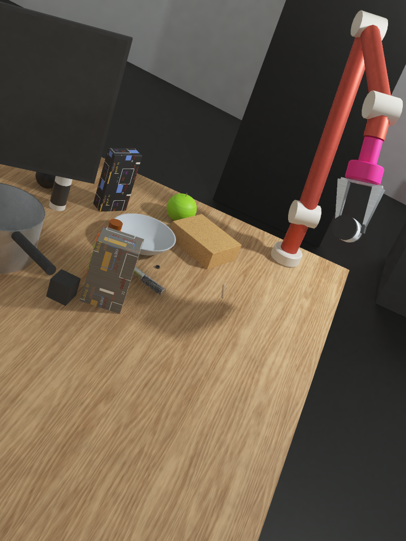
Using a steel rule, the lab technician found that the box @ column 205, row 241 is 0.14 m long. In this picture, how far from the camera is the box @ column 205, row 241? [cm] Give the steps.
Actual span ≈ 14.0 cm (given)
Opposite edges: (177, 220), (230, 261)
Span in the image = √((230 − 177)² + (261 − 220)²) = 67 px
Focal length ≈ 750 px
Depth = focal length × actual span / span in the image = 750 × 14.0 / 67 = 156.7 cm
